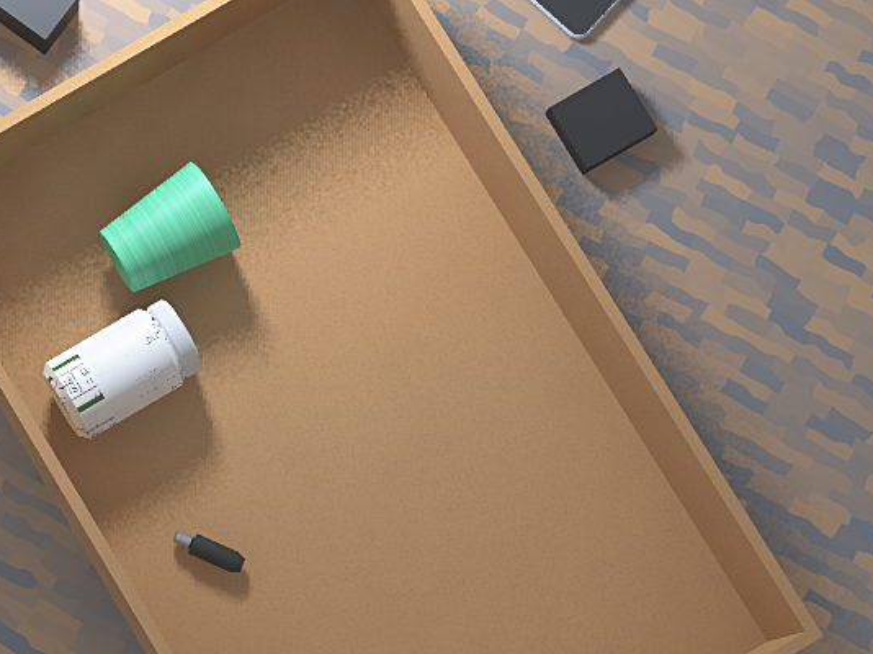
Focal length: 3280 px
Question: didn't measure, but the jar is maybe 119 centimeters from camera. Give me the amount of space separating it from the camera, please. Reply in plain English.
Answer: Roughly 233 centimeters from the viewpoint.

